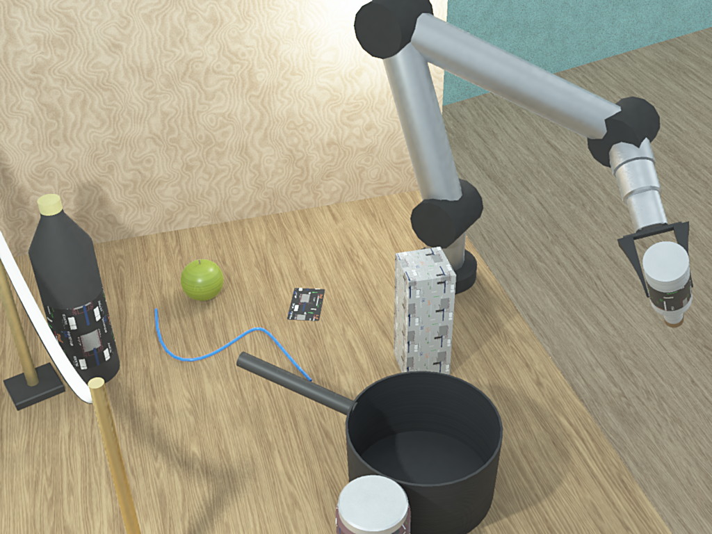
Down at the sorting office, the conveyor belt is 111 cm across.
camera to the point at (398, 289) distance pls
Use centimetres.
132.9 cm
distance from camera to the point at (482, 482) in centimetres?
110.7 cm
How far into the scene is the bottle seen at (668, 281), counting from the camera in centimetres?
122.5 cm
